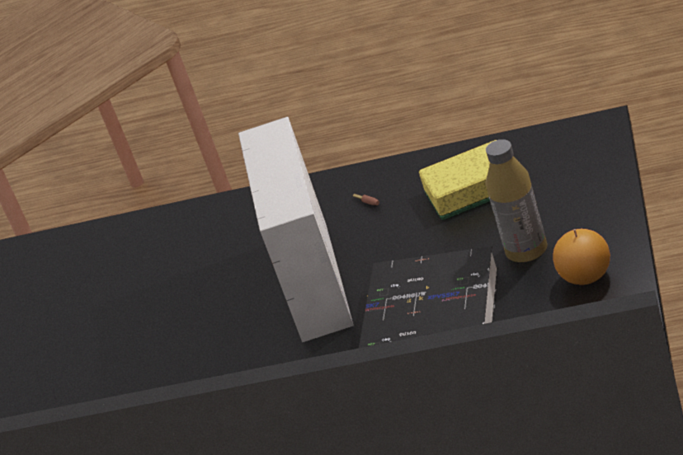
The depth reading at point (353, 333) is 2.22 m.
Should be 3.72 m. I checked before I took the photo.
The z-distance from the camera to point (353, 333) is 3.72 m.
